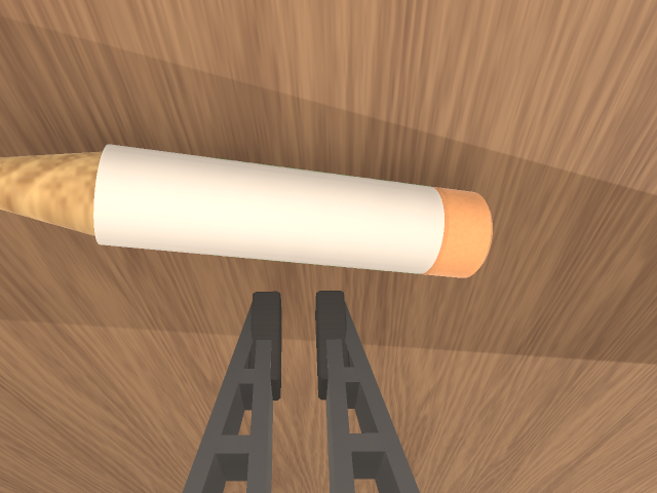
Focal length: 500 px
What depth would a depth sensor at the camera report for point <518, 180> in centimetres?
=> 11.2cm
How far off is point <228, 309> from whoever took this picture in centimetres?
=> 14.2cm
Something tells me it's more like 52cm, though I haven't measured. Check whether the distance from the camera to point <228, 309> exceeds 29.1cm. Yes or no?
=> no
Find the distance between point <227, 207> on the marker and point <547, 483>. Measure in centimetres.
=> 32.7cm
